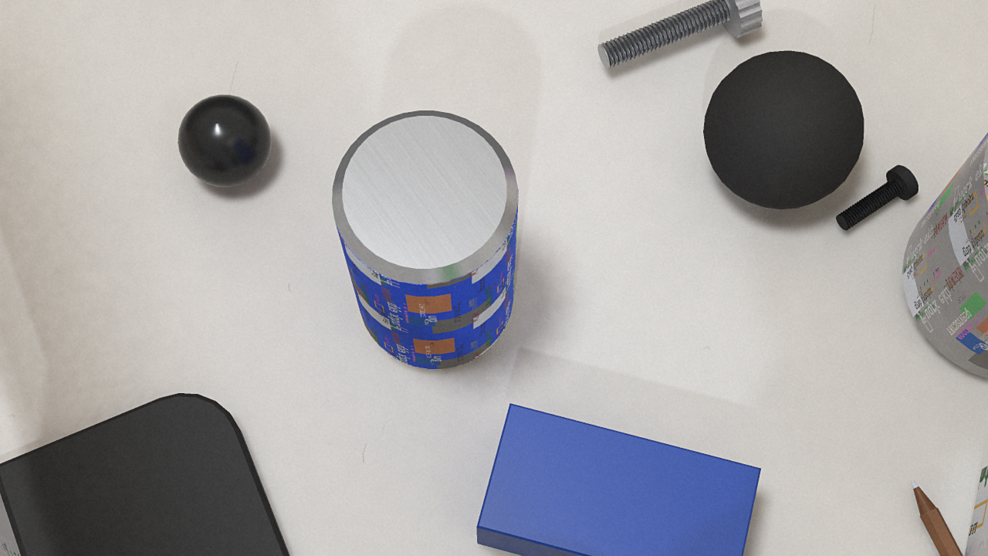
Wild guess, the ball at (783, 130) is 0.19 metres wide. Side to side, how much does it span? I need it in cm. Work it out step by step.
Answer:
Depth: about 60.9 cm
Opposite edges: (708, 104), (859, 154)
Size in the image = sqrt((859 - 708)^2 + (154 - 104)^2) = 159 px
Focal length: about 1470 px
Actual size = depth * size in the image / focal length = 60.9 * 159 / 1470 = 6.6 cm
